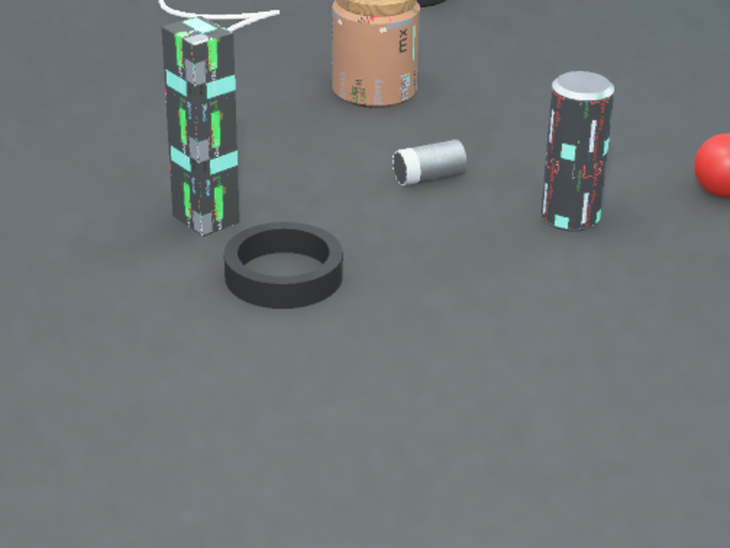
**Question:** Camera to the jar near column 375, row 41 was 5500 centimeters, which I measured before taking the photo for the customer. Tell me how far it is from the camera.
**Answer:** I think there's been a mix-up: it looks like 149.1 centimeters, not 5500 centimeters.

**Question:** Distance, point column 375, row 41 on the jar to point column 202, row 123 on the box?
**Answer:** About 29.3 centimeters

